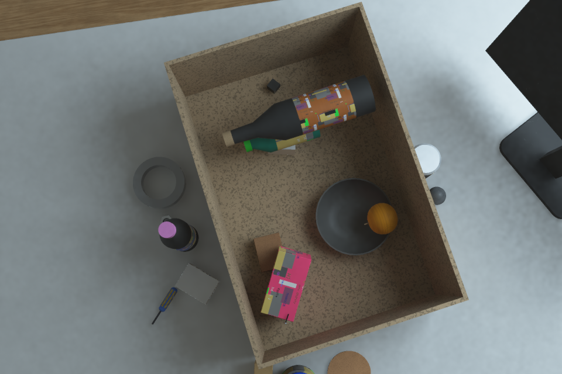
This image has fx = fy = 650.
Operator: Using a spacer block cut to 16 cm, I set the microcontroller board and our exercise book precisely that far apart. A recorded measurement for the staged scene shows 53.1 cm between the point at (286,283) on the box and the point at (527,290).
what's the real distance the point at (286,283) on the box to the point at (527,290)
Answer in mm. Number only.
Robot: 531
